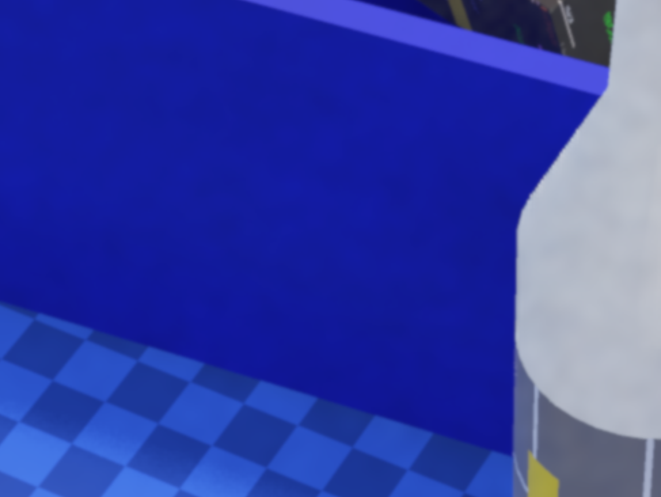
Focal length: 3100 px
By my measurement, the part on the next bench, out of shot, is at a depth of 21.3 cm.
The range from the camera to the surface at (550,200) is 80.2 cm.
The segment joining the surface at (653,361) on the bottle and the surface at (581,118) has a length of 11.6 cm.
